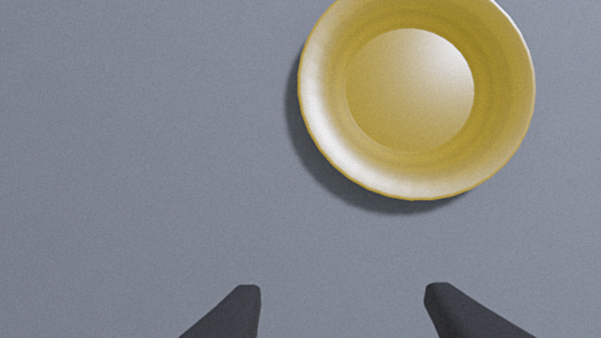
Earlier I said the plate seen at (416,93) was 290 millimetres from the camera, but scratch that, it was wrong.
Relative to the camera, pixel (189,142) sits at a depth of 329 millimetres.
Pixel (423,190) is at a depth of 298 millimetres.
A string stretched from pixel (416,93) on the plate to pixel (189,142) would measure 223 millimetres.
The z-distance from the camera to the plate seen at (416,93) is 323 millimetres.
